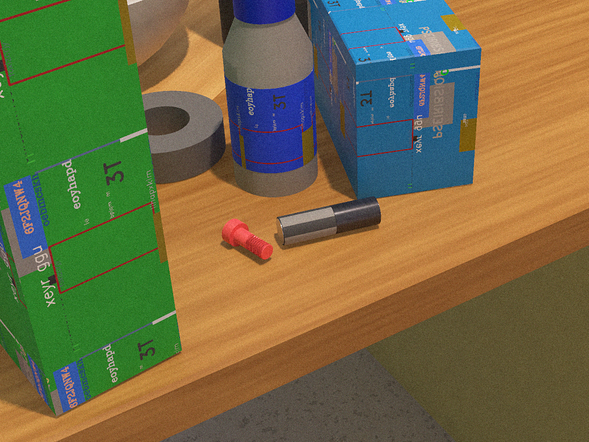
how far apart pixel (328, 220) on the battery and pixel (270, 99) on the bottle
I'd say 66 mm.

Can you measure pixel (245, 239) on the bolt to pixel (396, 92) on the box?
Somewhere around 101 mm.

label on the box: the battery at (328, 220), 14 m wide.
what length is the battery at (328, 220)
About 51 mm, I think.

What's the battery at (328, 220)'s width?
About 14 mm, going by the photo. Is 14 m a typo?

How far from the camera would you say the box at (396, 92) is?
Roughly 483 mm from the viewpoint.

